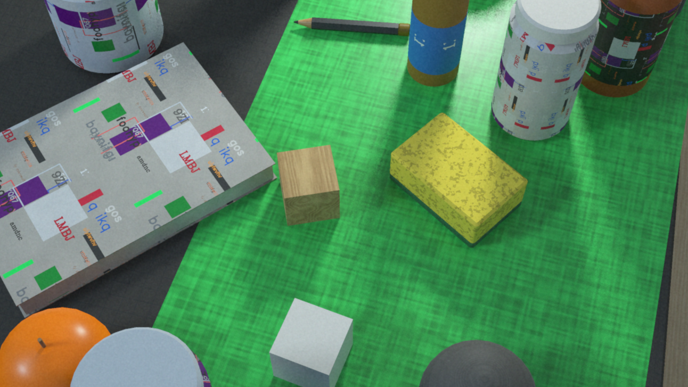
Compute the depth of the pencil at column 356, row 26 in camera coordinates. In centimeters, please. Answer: 79.3 centimeters
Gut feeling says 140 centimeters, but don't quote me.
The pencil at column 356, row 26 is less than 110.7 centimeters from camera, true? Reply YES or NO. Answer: YES
